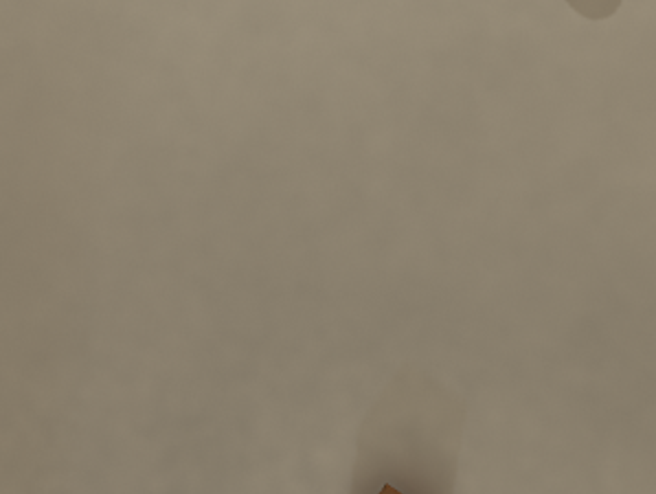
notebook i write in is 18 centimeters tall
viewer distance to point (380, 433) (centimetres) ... 44.6
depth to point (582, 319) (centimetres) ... 43.1
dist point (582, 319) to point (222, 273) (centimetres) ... 13.8
